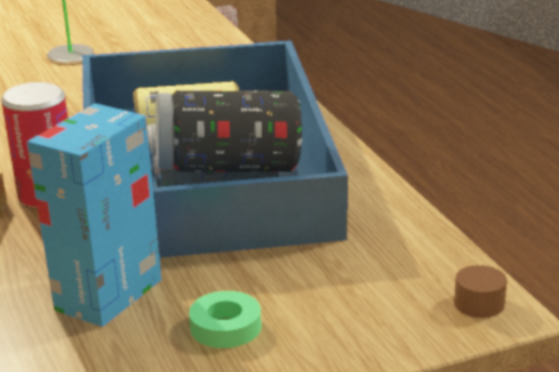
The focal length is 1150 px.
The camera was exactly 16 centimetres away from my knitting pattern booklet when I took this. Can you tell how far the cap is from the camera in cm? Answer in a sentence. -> It's roughly 105 centimetres from the lens.
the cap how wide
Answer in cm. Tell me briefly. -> Somewhere near 5 centimetres.
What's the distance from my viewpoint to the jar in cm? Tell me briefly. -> About 115 centimetres.
